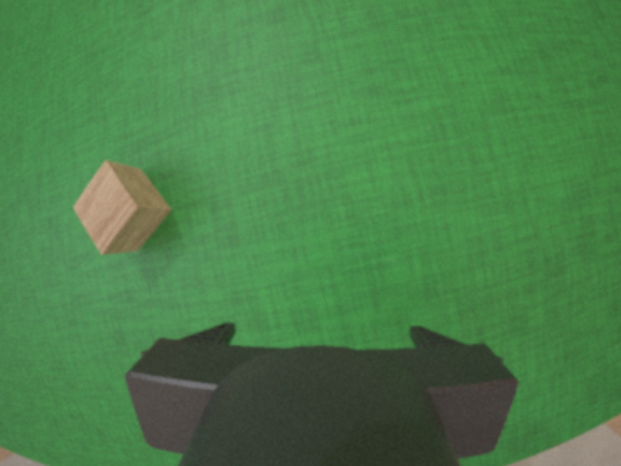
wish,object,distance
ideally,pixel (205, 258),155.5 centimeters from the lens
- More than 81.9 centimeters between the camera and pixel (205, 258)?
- No.
